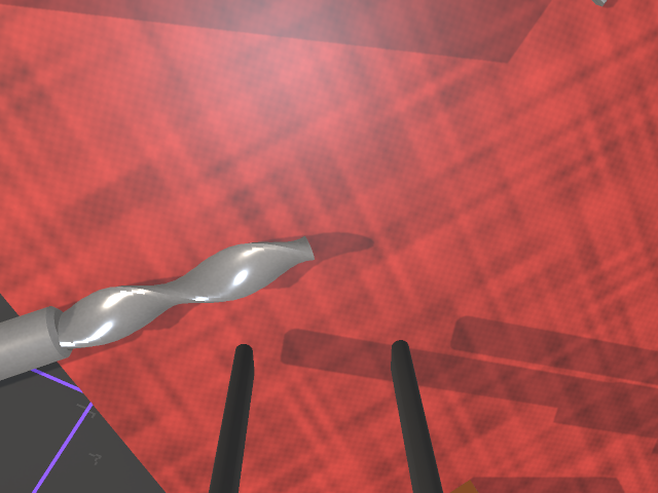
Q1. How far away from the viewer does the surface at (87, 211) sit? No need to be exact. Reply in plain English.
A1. It's 14 cm away.

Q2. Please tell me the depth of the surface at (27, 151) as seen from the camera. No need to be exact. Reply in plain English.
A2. It's about 13 cm away.

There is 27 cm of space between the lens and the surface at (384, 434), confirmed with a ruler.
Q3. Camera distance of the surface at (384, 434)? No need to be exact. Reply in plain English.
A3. That's given as 27 cm.

